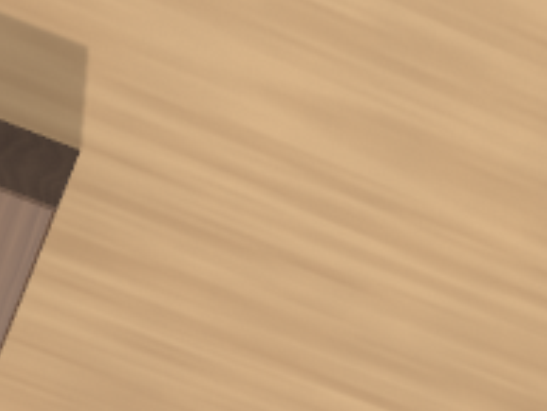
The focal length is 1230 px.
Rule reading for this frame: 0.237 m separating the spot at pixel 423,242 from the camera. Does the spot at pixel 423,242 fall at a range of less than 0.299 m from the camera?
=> yep
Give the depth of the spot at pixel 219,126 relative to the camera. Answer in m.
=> 0.227
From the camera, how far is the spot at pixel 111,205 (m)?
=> 0.235
